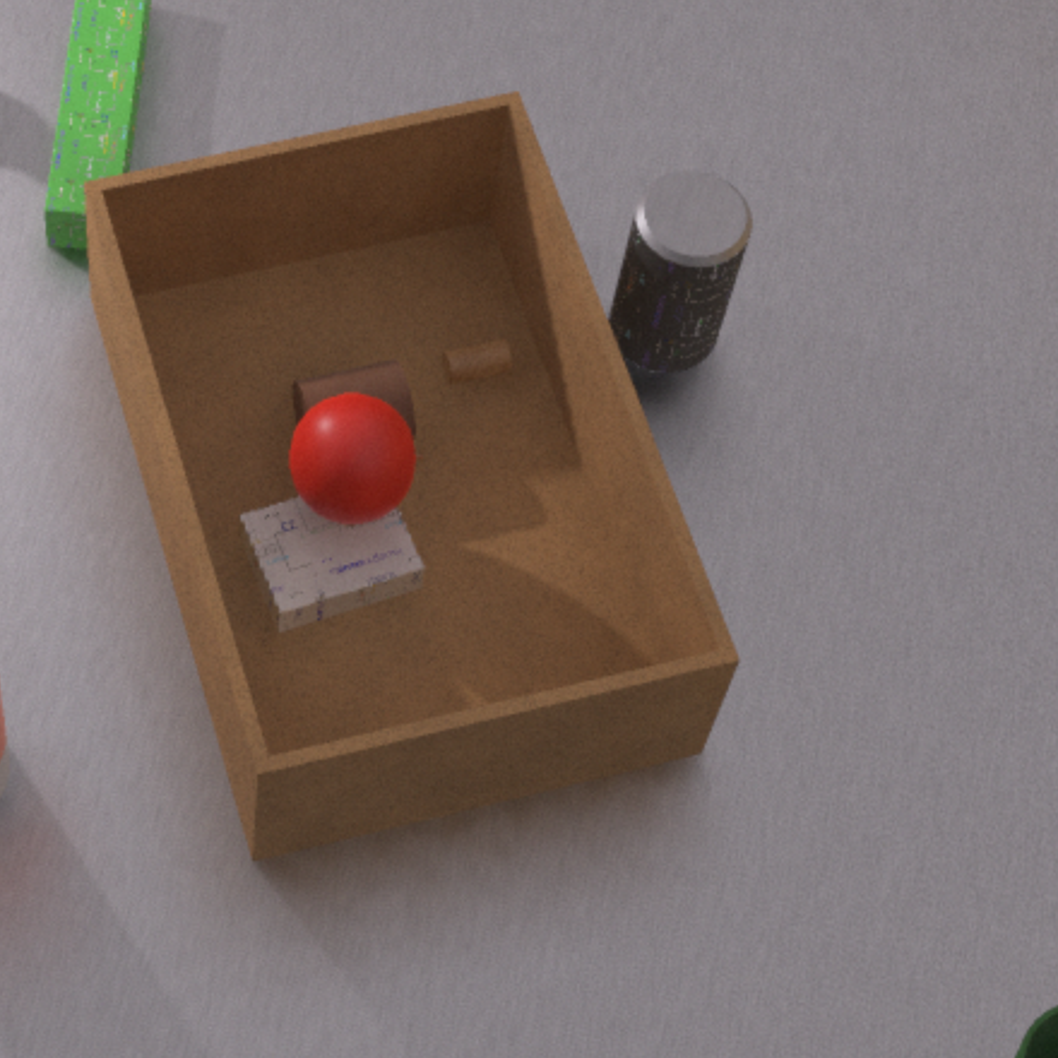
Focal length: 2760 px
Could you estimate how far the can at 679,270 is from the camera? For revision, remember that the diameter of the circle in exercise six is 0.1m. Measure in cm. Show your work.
True size: about 6.4 cm
Edges: (624, 258), (733, 285)
Size in pixels = sqrt((733 - 624)^2 + (285 - 258)^2) = 112 px
Depth = focal length * true size / size in pixels = 2760 * 6.4 / 112 = 157.7 cm
